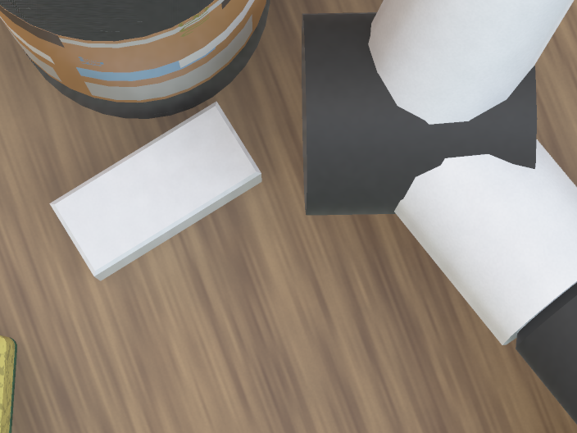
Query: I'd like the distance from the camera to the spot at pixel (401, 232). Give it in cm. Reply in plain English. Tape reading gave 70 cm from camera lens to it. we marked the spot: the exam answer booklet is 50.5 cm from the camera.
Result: 70 cm.
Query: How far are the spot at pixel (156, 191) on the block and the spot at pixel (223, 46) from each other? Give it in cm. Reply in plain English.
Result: I get 6.7 cm.
